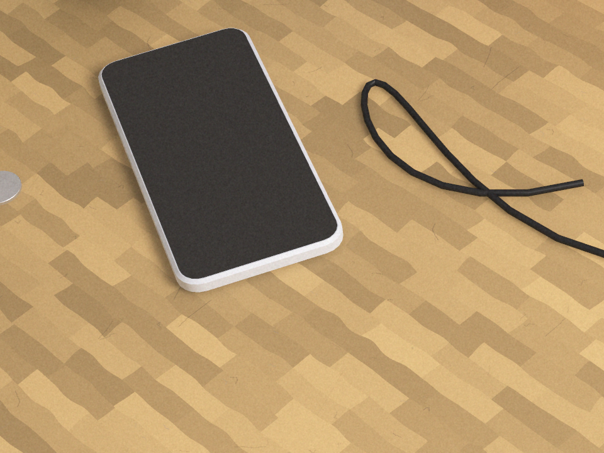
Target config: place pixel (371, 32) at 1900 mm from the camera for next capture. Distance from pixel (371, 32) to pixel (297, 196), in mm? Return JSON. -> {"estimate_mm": 123}
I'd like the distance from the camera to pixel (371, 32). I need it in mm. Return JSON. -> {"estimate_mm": 1003}
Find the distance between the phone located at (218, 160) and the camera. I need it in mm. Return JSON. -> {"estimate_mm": 940}
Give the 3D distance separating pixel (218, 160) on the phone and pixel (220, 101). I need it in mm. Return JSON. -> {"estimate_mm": 40}
